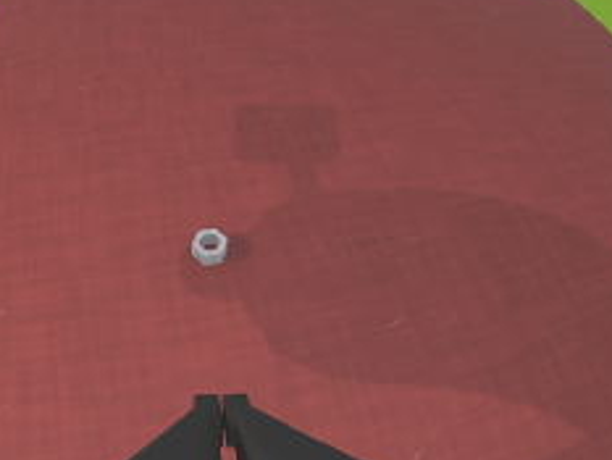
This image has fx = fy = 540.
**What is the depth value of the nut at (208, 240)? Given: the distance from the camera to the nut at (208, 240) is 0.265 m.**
0.265 m

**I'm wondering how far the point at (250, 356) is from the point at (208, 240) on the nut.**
roughly 0.064 m

